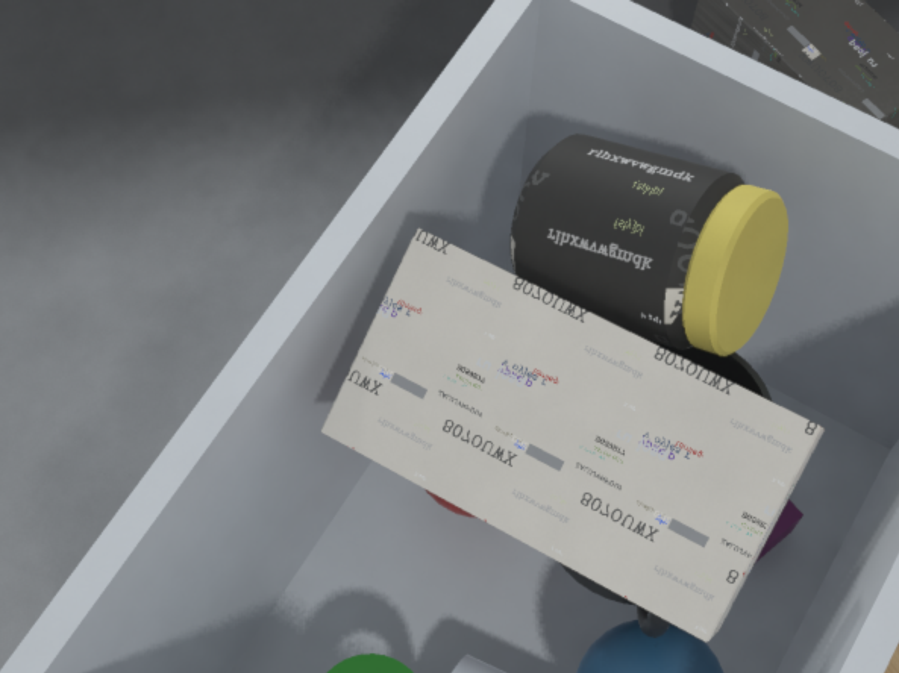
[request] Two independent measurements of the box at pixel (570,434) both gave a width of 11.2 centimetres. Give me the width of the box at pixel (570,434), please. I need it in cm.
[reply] 11.2
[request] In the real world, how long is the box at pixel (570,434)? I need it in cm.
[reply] 22.1
